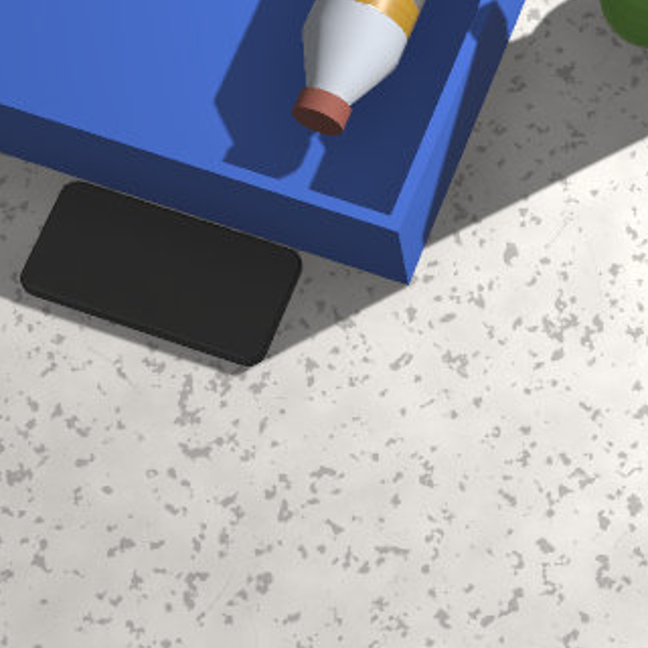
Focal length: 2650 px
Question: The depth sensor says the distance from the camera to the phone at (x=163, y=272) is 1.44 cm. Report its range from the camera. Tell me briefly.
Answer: I think there's been a mix-up: it looks like 1.44 m, not 1.44 cm.

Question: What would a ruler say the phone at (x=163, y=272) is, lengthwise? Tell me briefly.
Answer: Roughly 0.14 m at its longest.

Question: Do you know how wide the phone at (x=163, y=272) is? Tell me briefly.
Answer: Just about 0.07 m.

